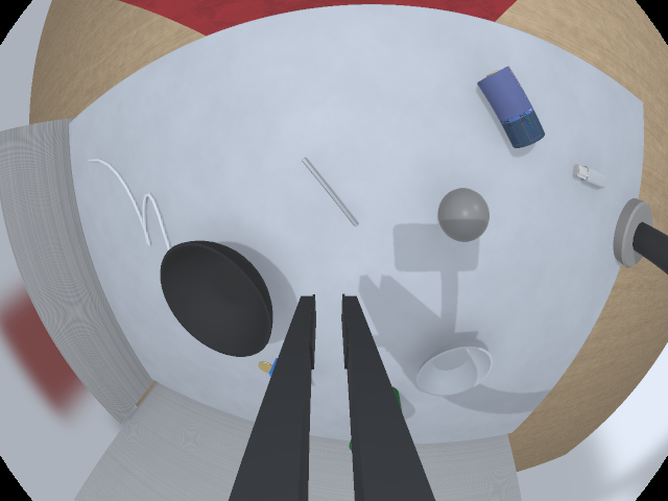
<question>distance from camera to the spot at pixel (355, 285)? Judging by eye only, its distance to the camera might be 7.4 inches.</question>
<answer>9.4 inches.</answer>
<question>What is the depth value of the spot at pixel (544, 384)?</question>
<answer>10.3 inches.</answer>
